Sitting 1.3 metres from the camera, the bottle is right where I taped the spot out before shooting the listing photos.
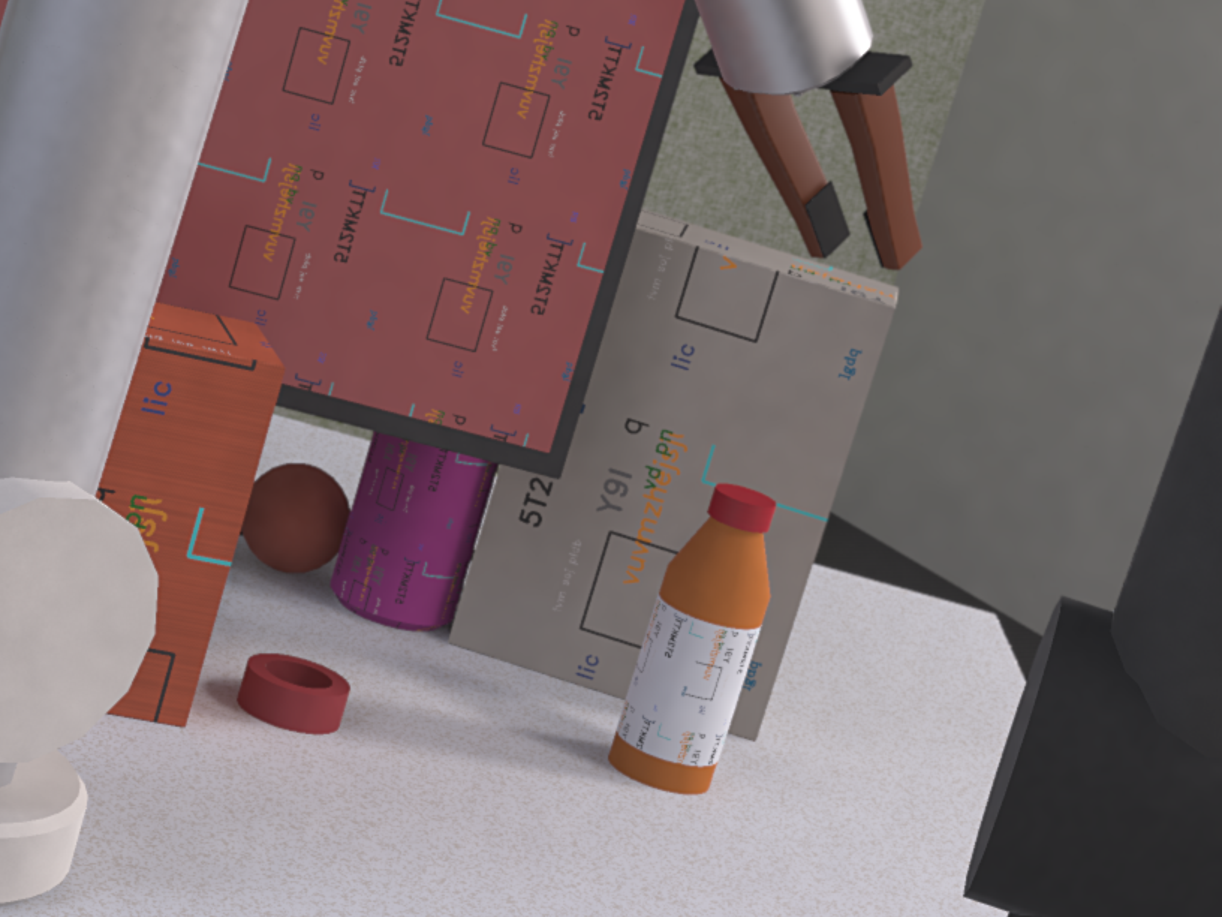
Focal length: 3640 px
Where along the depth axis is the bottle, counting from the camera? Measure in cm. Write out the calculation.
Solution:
Depth = 130.0 cm (given)
No estimate is needed, so the answer is 130.0 cm.
